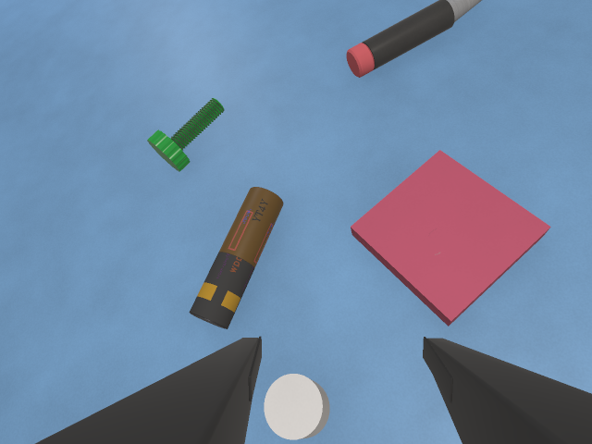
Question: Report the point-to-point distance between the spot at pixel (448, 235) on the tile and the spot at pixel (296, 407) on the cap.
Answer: approx. 9.2 cm

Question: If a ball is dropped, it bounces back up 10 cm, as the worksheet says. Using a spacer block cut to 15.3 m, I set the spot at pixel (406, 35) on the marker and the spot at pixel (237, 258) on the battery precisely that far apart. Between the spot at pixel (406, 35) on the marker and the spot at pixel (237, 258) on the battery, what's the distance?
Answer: It looks closer to 15.3 cm, so I'd double-check that 15.3 m.

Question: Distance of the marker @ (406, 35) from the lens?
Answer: approx. 21.8 cm

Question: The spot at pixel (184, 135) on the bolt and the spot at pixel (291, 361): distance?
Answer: approx. 13.2 cm

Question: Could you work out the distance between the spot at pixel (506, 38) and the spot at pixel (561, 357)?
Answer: approx. 17 cm

